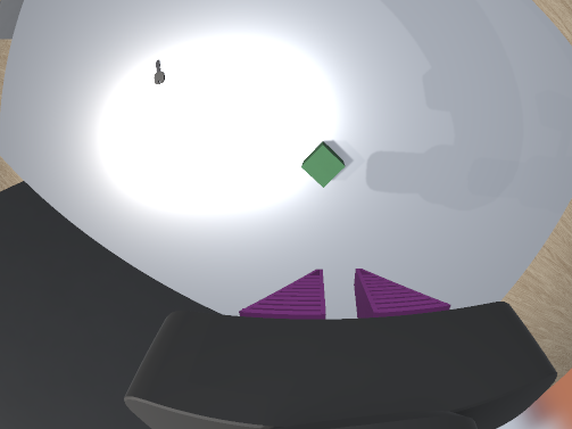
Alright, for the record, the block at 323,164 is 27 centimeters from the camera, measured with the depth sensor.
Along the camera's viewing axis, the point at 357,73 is 25.5 centimeters out.
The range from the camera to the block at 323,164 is 27 centimeters.
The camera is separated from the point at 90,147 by 34.1 centimeters.
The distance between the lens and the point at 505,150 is 25.4 centimeters.
